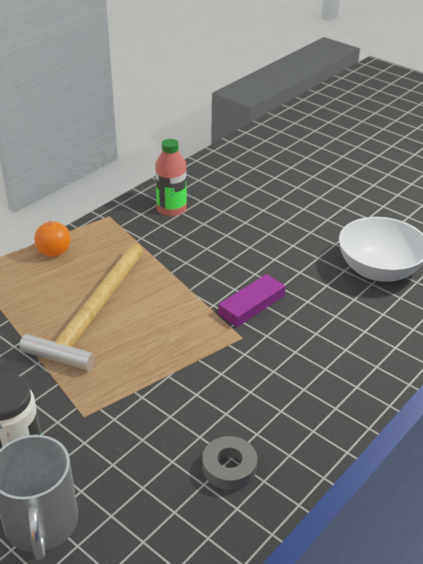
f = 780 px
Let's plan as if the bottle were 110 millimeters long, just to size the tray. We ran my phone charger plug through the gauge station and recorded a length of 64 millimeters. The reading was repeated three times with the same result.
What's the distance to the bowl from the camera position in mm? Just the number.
1350
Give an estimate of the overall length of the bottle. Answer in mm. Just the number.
142
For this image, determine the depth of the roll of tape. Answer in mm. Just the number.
963
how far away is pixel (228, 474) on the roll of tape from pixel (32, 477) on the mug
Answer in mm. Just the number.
238
